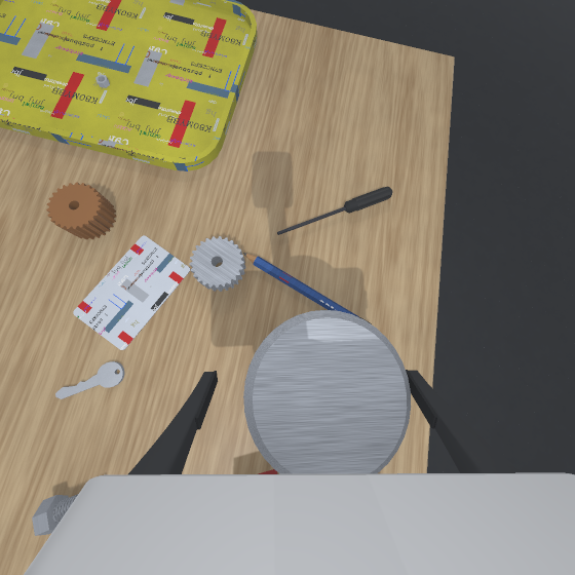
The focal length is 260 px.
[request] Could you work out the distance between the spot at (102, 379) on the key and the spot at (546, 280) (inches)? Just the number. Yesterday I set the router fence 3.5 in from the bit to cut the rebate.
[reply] 60.7
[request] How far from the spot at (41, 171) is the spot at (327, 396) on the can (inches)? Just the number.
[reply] 12.3
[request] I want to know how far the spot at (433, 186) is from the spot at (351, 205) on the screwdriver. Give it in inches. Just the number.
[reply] 3.8
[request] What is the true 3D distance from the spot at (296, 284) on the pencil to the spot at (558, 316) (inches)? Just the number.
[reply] 55.3
